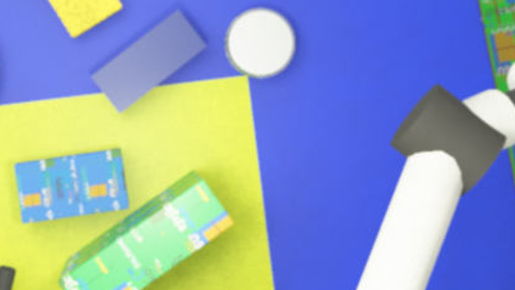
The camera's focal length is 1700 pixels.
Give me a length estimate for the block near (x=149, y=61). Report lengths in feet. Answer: 0.4 ft.
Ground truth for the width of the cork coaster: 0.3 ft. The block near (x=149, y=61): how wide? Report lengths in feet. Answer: About 0.2 ft across.
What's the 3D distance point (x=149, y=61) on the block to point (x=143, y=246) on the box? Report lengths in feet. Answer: About 1.1 ft, straight-line.
